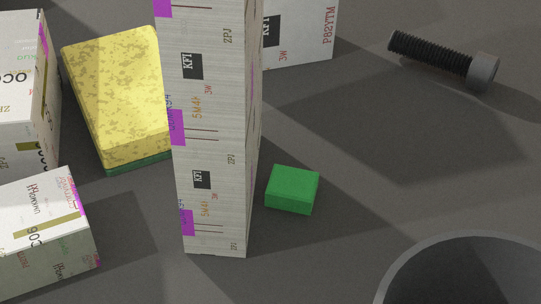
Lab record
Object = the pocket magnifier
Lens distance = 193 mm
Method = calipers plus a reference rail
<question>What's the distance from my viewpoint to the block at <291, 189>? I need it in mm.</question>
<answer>Roughly 383 mm</answer>
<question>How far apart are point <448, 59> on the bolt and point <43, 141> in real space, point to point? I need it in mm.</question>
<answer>Roughly 260 mm</answer>
